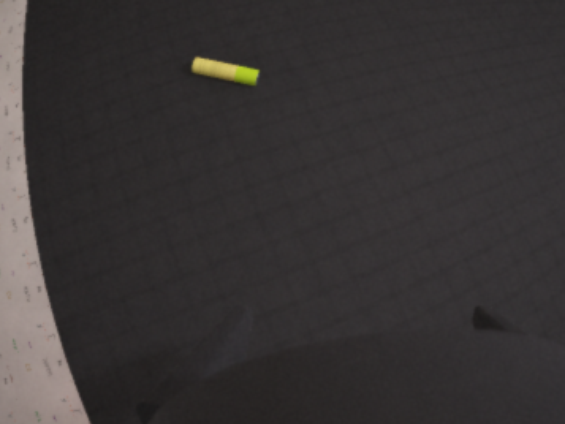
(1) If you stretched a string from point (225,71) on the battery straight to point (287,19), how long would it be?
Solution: About 7.1 centimetres.
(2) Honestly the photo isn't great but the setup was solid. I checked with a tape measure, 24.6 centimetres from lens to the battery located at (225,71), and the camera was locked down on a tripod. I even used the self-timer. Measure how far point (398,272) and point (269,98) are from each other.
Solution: About 13.8 centimetres.
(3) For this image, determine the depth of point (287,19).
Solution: About 27.5 centimetres.
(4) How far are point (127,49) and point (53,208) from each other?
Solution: About 12.5 centimetres.
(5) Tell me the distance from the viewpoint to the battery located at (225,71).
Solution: 24.6 centimetres.
